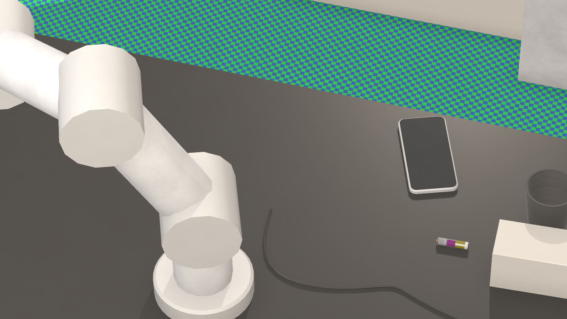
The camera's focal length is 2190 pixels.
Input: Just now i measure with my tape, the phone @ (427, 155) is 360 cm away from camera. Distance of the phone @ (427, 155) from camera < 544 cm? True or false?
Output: True
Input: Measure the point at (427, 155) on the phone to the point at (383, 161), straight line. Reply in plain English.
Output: The vector from the point at (427, 155) on the phone to the point at (383, 161) has a length of 7 cm.
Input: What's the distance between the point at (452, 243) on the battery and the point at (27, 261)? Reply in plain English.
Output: From the point at (452, 243) on the battery to the point at (27, 261) it is 67 cm.
